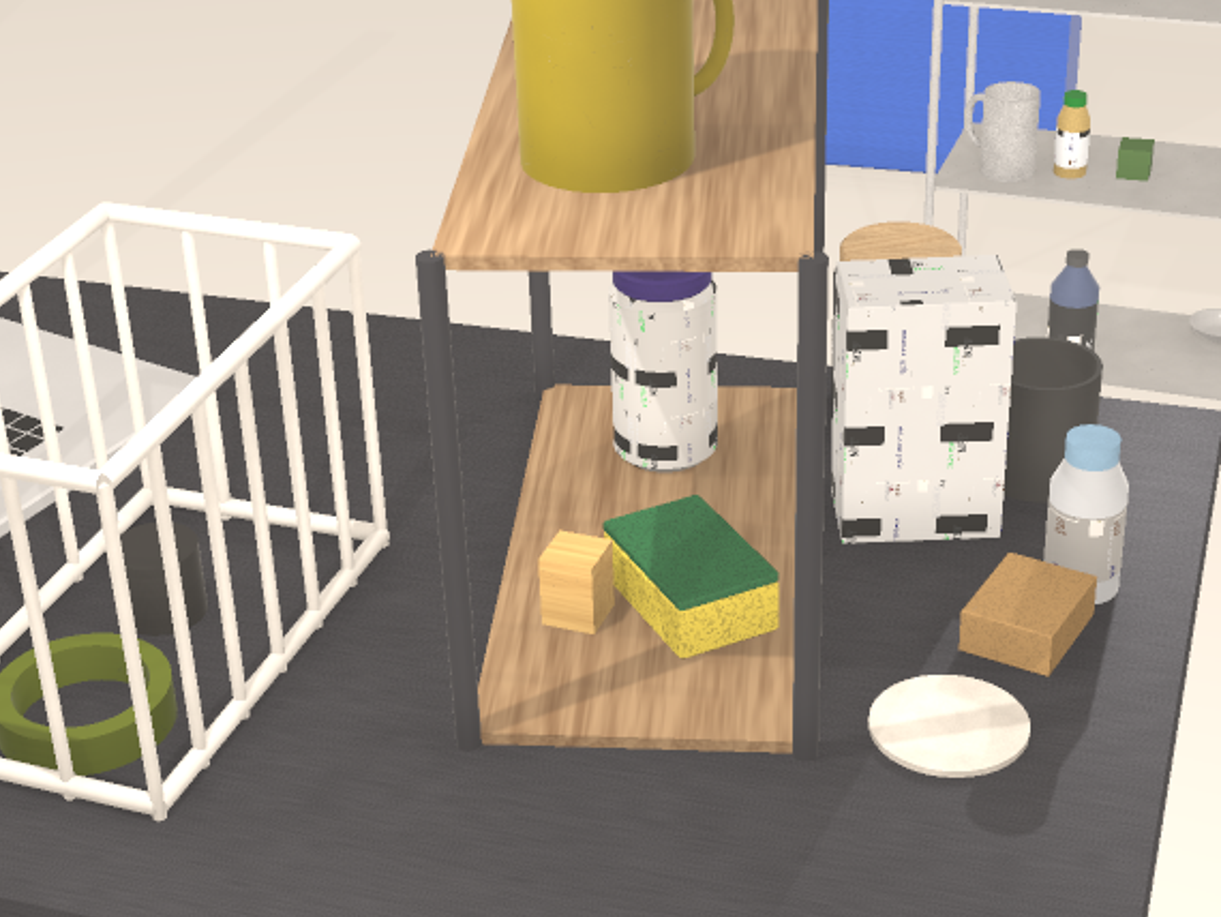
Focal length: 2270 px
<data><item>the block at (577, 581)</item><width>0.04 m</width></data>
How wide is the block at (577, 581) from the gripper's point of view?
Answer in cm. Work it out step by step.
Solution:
True span ~ 4.0 cm (from the question)
So the width is 4.0 cm.
